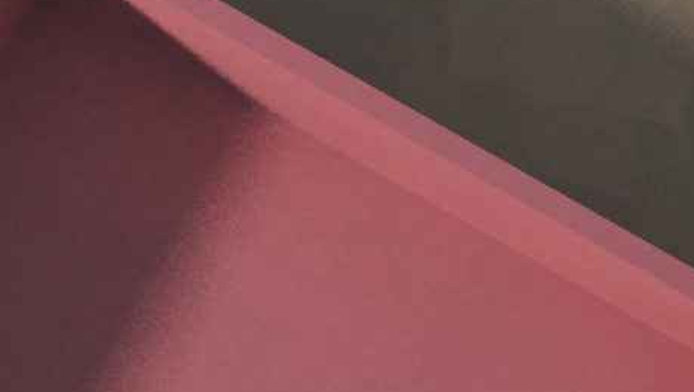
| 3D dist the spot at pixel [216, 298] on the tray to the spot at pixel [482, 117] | 7 cm |
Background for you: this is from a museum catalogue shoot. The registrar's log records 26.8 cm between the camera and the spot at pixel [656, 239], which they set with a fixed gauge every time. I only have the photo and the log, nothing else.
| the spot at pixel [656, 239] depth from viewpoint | 26.8 cm |
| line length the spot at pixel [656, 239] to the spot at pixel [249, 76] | 9.8 cm |
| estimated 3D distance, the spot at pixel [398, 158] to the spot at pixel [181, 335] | 5.7 cm |
